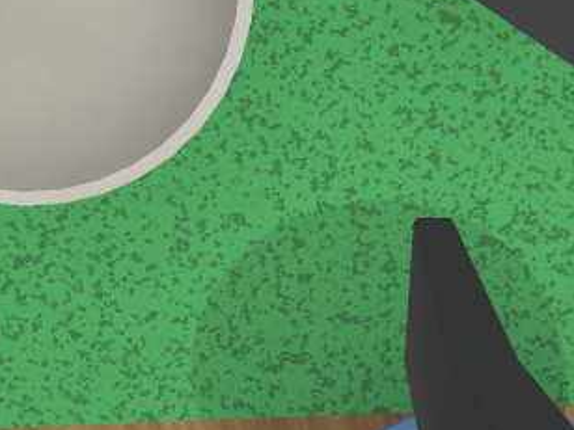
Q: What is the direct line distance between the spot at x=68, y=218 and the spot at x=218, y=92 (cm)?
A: 5.9cm.
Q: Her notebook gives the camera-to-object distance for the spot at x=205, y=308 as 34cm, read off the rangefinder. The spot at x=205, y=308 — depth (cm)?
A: 34cm.
